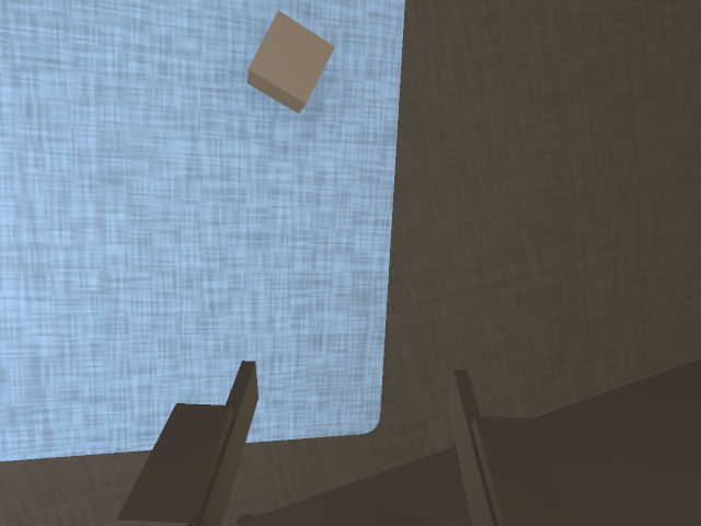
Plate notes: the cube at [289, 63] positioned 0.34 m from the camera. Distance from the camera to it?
0.34 m
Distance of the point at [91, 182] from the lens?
Approx. 0.36 m
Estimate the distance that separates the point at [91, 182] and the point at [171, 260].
Approx. 0.08 m
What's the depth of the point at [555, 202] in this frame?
Approx. 0.46 m
